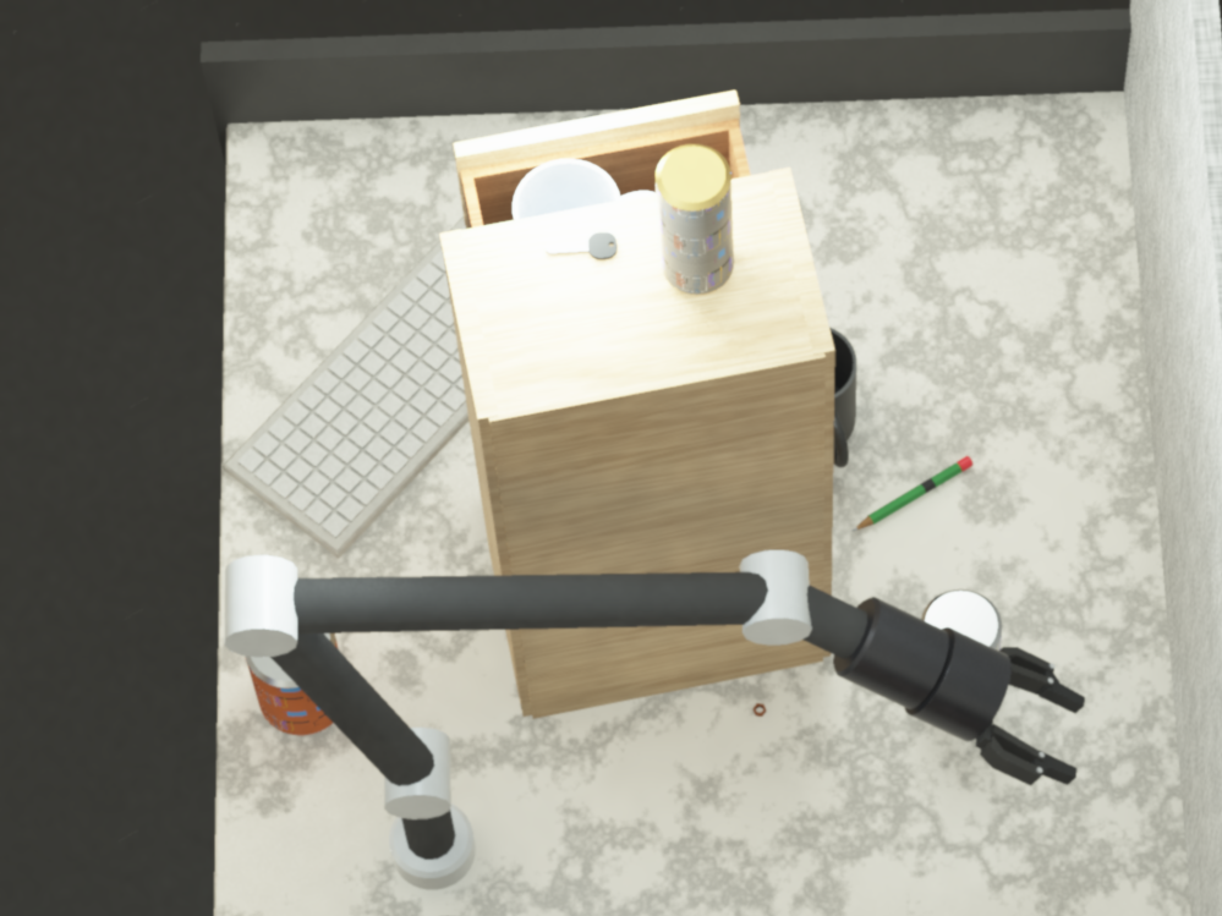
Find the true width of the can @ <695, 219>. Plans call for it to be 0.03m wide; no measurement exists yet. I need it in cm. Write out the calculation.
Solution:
Distance from the camera ≈ 314.8 cm
Opposite edges: (658, 220), (731, 218)
Apparent size = √((731 - 658)² + (220 - 218)²) = 73 px
Focal length ≈ 4490 px
Real size = distance from the camera × apparent size / focal length = 314.8 × 73 / 4490 = 5.1 cm
